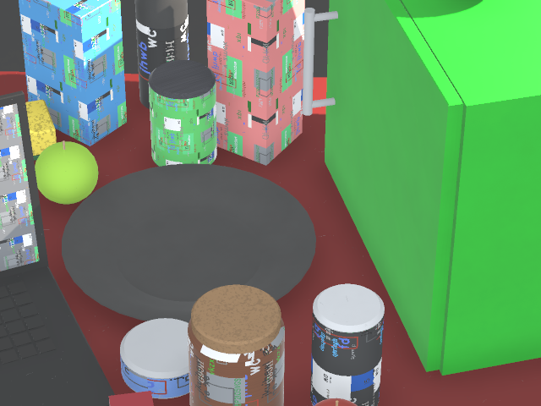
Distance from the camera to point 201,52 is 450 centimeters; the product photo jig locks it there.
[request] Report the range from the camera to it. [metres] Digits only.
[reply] 4.5
